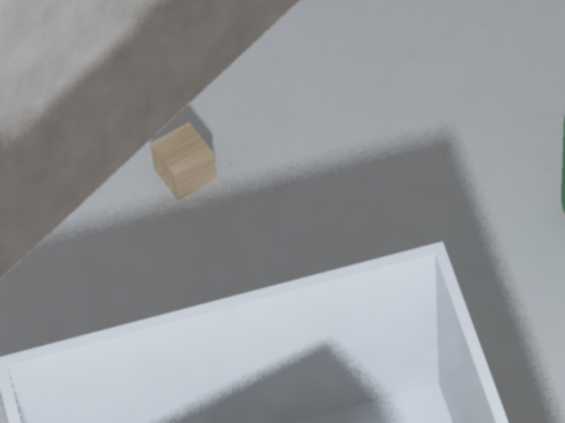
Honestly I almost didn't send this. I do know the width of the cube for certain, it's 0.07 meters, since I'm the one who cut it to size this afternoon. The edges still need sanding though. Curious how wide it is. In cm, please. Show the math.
True size ≈ 7.0 cm (from the question)
So the width is 7.0 cm.
